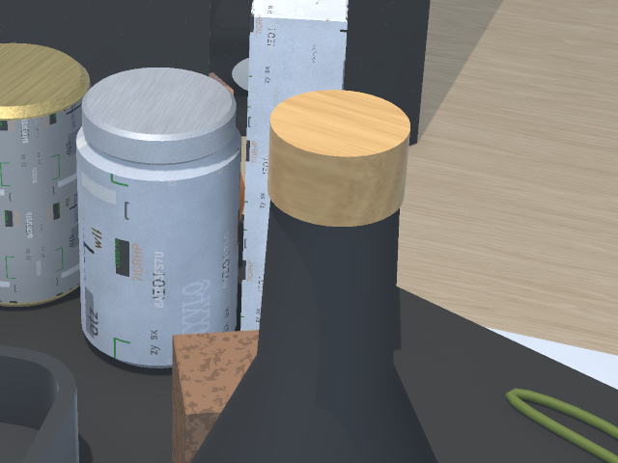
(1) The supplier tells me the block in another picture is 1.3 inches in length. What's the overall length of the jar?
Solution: Maybe 5.4 inches.
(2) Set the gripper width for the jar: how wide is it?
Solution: I'd put it at 2.8 inches.
